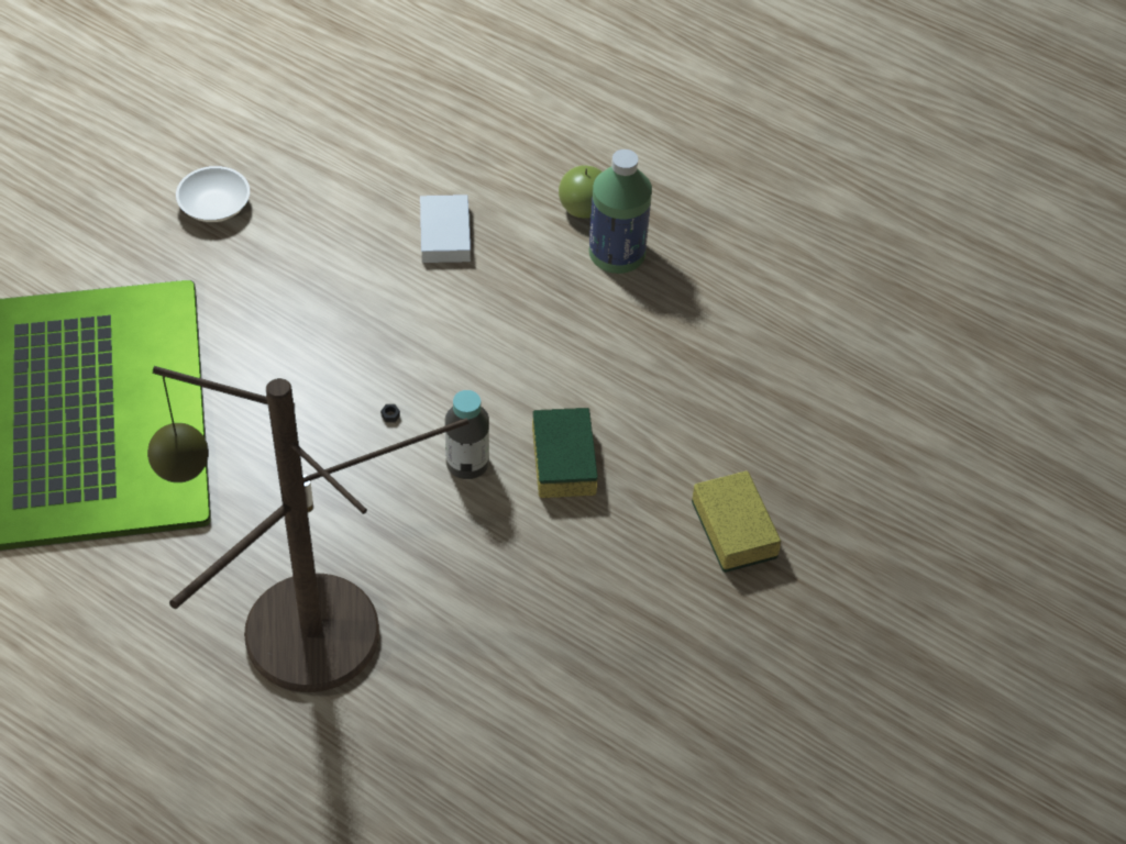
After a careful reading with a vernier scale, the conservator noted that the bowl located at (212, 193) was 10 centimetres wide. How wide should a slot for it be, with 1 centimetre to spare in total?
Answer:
11 centimetres
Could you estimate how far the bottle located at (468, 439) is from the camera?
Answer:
234 centimetres
